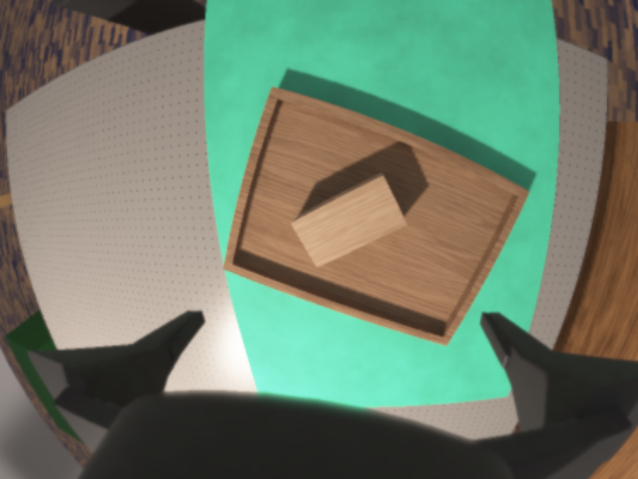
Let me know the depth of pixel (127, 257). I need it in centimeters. 29.6
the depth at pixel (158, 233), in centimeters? 27.9
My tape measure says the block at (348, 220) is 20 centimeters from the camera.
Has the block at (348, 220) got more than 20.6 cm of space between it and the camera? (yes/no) no
